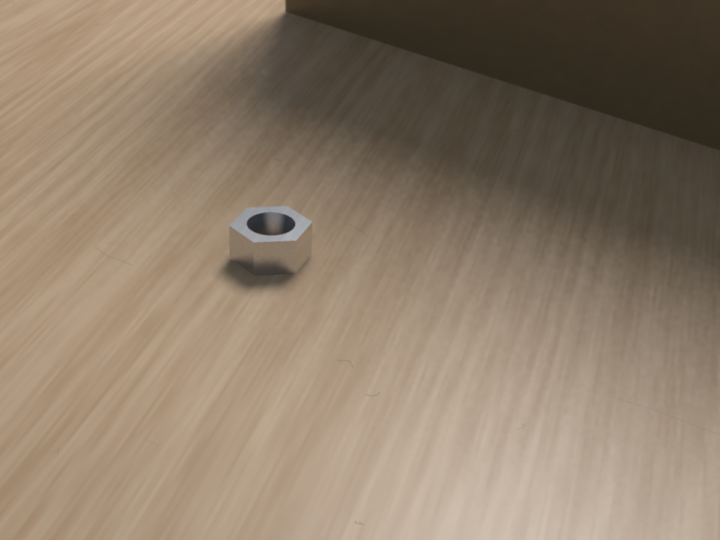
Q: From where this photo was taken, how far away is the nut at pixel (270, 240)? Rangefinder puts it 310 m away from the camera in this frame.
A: About 308 mm, going by the photo. Is 310 m a typo?
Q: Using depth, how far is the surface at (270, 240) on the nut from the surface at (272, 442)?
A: 70 mm.
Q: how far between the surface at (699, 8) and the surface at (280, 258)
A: 168 mm.
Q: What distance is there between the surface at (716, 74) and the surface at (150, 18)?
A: 224 mm.
